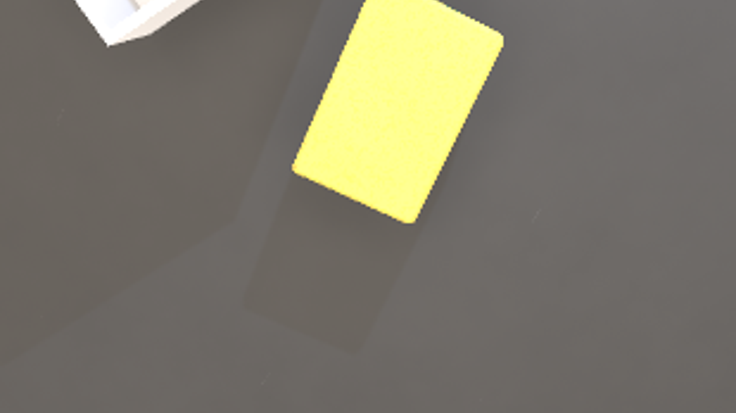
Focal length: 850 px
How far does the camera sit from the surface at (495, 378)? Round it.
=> Roughly 50 centimeters
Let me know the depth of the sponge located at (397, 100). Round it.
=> Roughly 42 centimeters
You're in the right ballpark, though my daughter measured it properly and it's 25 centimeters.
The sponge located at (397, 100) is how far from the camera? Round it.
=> 25 centimeters
